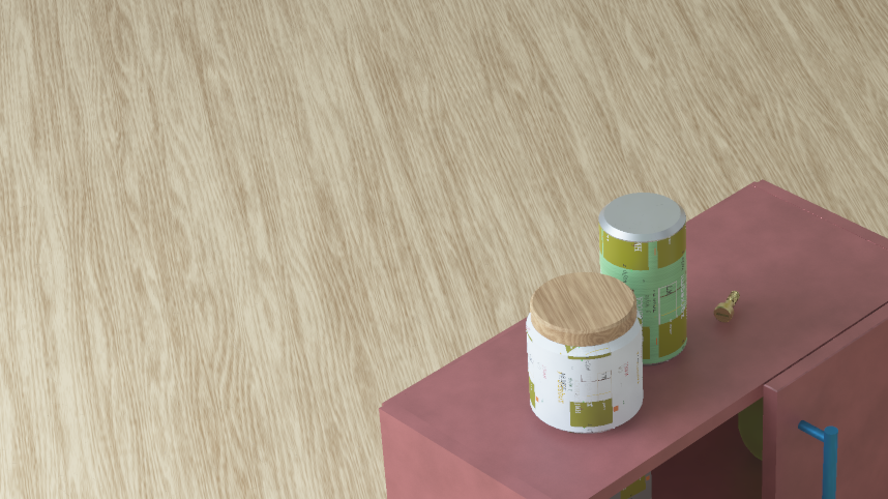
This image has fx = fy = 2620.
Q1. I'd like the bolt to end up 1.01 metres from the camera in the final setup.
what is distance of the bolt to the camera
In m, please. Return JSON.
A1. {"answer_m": 2.06}

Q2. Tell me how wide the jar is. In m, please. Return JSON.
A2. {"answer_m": 0.08}

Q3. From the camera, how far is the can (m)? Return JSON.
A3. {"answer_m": 1.97}

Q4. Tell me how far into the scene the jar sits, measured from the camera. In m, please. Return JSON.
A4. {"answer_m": 1.91}

